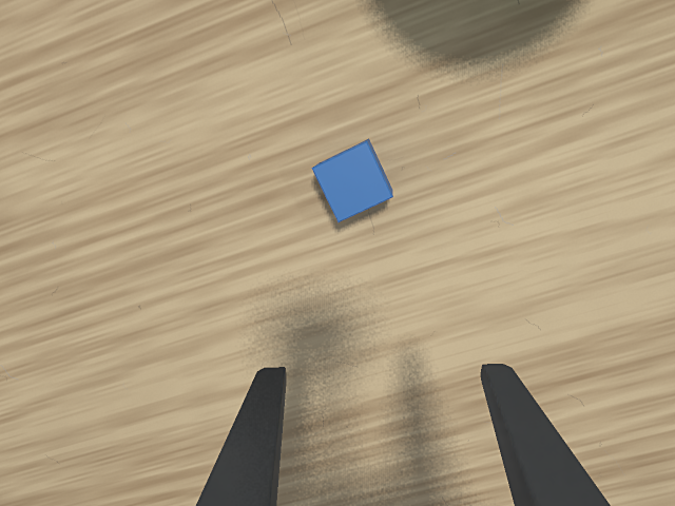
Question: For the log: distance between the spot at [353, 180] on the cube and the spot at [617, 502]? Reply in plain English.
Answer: From the spot at [353, 180] on the cube to the spot at [617, 502] it is 7.9 inches.

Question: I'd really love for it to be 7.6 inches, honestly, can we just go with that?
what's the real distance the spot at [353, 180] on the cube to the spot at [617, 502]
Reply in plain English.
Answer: As the crow flies, the spot at [353, 180] on the cube to the spot at [617, 502] is 7.9 inches.

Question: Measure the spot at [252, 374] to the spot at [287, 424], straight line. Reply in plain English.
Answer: Going straight from the spot at [252, 374] to the spot at [287, 424] covers 1.2 inches.

